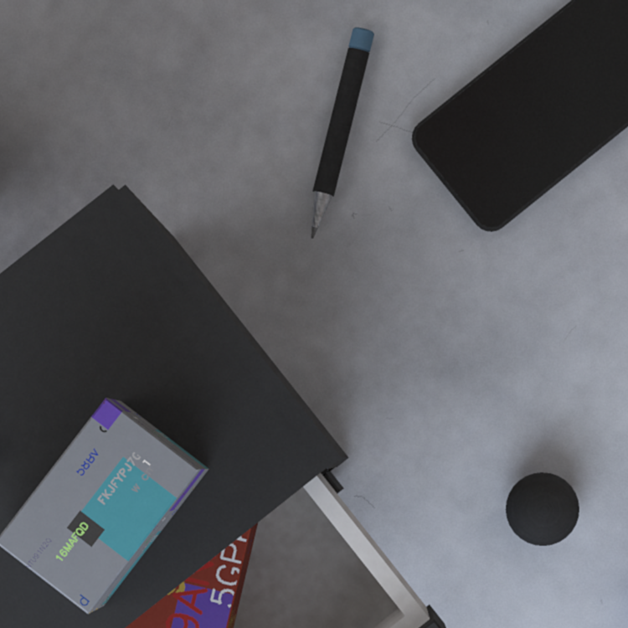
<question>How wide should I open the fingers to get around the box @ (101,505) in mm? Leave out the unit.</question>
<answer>54</answer>
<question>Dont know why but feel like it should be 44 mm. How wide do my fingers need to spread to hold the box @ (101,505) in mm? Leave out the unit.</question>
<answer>54</answer>
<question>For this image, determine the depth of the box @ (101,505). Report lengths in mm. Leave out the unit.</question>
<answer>1187</answer>
